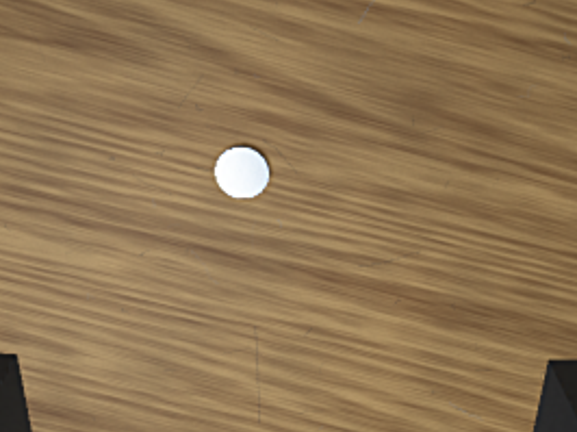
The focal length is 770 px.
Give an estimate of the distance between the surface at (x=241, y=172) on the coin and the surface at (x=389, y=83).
2.8 in.

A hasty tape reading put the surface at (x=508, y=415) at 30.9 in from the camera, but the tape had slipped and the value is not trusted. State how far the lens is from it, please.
14.8 in.

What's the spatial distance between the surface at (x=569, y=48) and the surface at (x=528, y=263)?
3.7 in.

